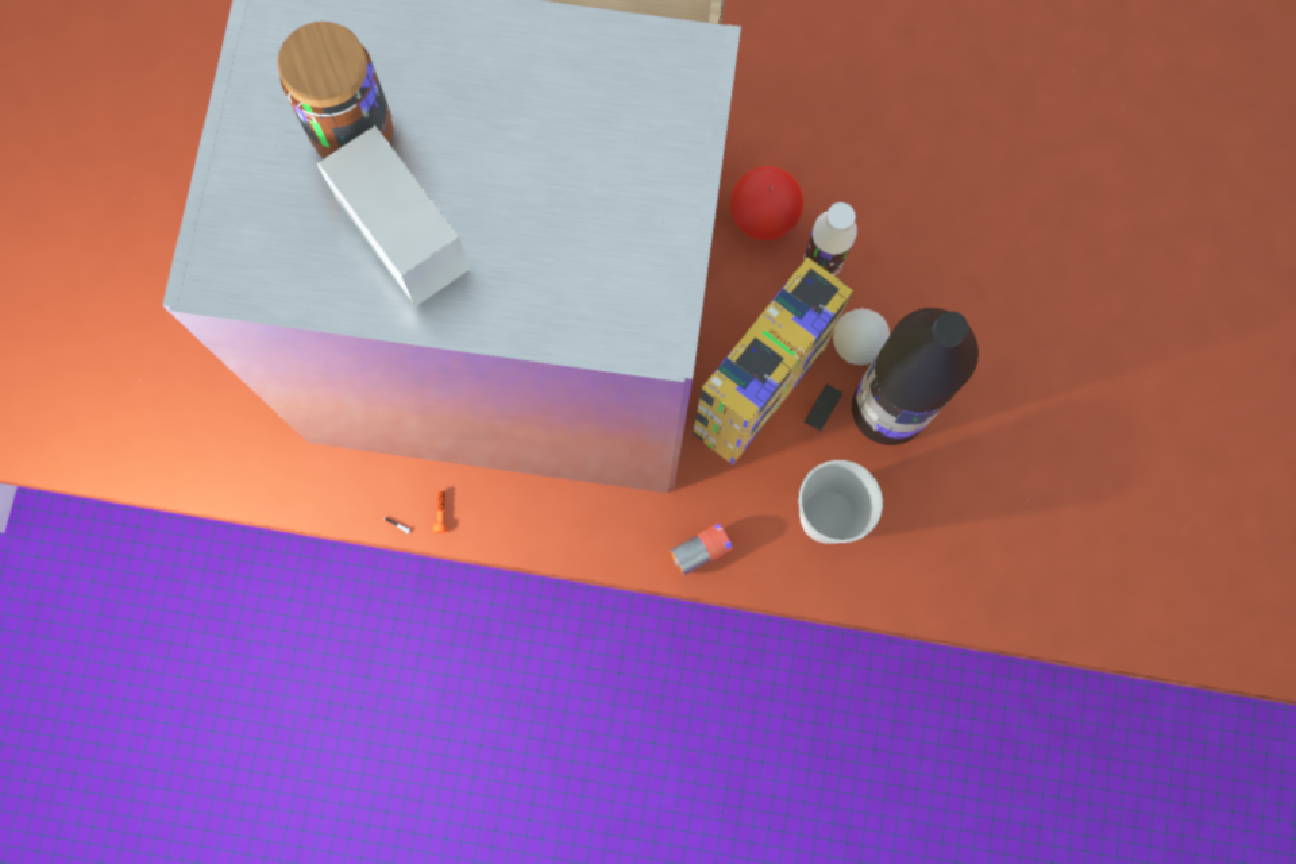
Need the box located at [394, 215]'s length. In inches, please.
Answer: 5 inches.
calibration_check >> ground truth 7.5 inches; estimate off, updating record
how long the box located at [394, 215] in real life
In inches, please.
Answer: 7.5 inches.
